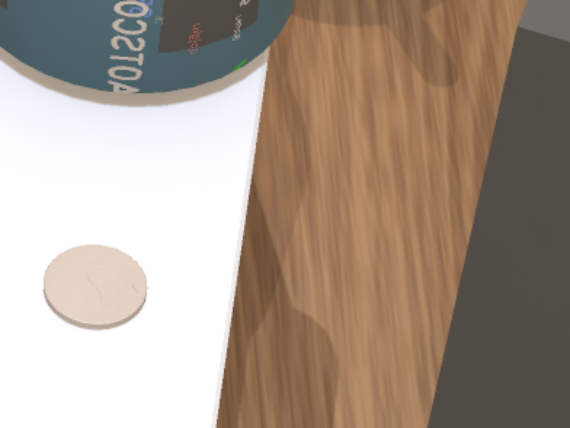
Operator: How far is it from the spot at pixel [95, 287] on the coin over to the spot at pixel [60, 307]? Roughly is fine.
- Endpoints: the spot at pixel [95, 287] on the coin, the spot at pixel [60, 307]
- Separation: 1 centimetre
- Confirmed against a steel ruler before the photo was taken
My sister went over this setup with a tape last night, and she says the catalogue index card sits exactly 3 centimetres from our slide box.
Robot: 1 centimetre
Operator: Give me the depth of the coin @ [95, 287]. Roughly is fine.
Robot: 75 centimetres
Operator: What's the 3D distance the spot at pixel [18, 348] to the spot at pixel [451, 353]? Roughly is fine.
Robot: 11 centimetres
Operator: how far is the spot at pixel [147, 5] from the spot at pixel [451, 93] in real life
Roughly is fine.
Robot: 29 centimetres
